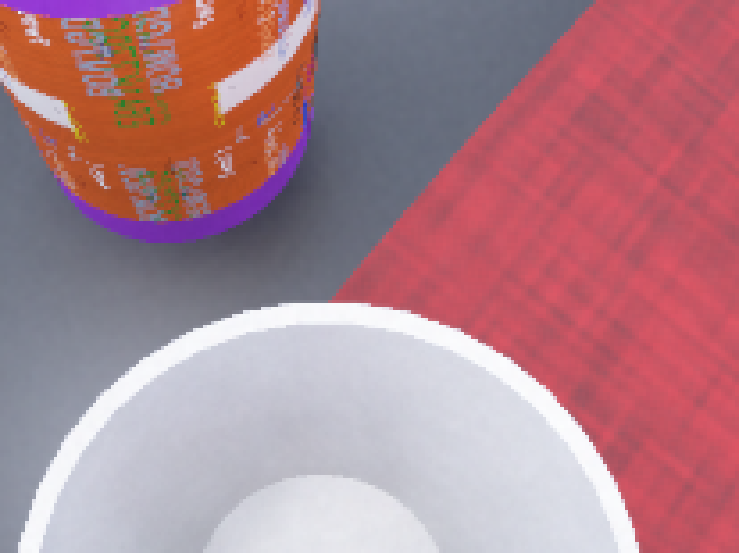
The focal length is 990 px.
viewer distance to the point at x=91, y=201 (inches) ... 8.8
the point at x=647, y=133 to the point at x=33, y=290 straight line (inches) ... 6.4
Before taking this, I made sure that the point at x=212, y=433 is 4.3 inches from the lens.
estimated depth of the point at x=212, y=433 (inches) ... 4.3
